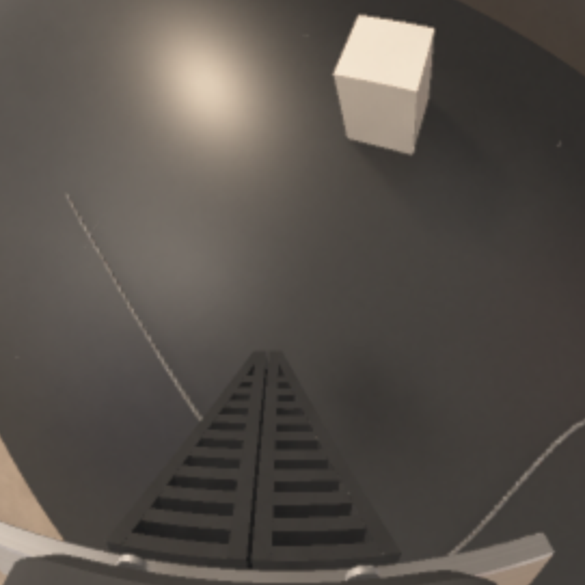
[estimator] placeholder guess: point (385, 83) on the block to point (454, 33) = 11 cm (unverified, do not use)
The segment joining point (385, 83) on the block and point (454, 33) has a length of 15 cm.
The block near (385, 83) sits 19 cm from the camera.
